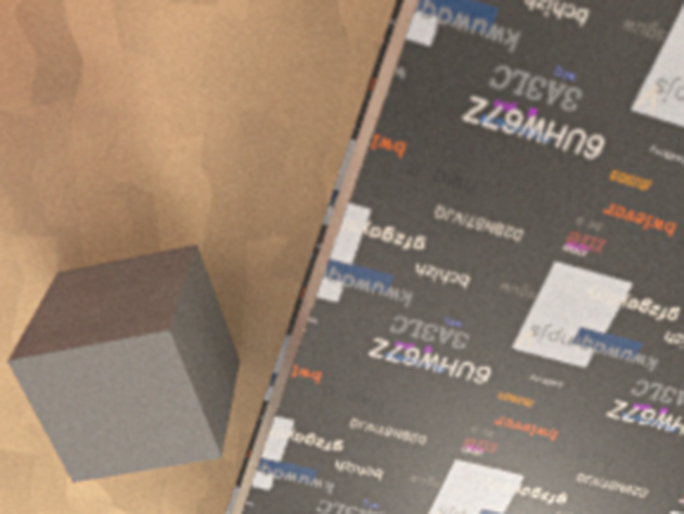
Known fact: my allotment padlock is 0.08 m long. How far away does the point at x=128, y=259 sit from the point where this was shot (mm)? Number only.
208
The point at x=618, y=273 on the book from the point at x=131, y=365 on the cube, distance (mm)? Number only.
100
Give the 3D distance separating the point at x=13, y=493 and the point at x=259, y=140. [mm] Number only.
131
